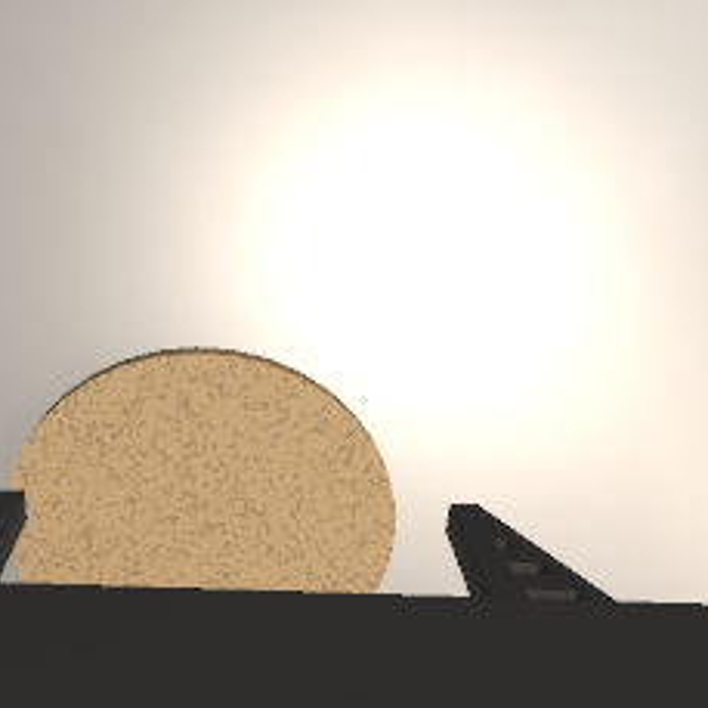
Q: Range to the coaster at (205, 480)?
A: Maybe 18.9 centimeters.
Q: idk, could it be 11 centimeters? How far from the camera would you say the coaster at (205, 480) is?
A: Its depth is about 18.9 centimeters.
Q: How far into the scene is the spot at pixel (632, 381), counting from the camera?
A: Roughly 19.9 centimeters.
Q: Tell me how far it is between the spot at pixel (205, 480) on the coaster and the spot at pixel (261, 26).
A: ~10.7 centimeters
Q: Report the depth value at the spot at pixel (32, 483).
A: 18.3 centimeters or so.
